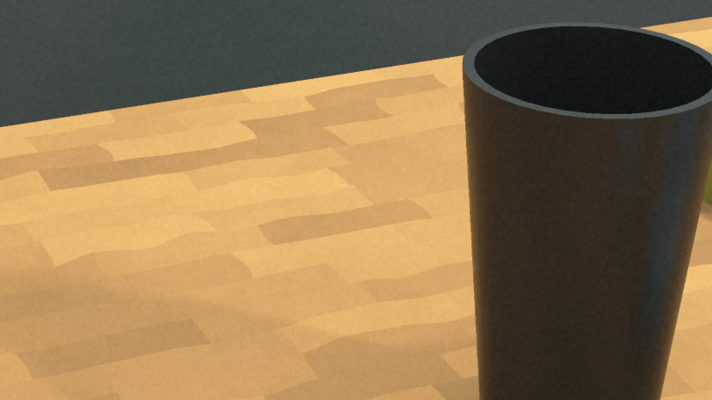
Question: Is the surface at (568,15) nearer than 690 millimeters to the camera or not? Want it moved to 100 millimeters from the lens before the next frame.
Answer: no

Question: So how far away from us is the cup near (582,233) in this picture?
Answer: about 482 millimeters

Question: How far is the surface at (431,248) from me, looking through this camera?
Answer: about 646 millimeters

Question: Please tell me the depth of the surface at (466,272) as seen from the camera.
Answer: about 631 millimeters

